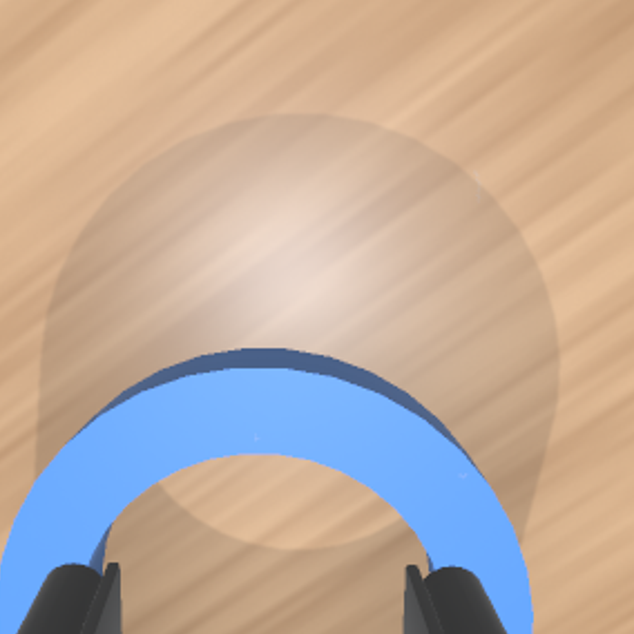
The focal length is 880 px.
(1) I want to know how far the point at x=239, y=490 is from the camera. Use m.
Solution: About 0.198 meters.
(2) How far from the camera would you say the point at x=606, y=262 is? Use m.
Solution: About 0.194 meters.
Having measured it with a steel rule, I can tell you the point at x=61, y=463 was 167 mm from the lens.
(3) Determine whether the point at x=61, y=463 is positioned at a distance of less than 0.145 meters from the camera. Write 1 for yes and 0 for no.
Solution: 0
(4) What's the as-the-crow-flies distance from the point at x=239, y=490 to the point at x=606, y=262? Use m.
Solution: About 0.091 meters.
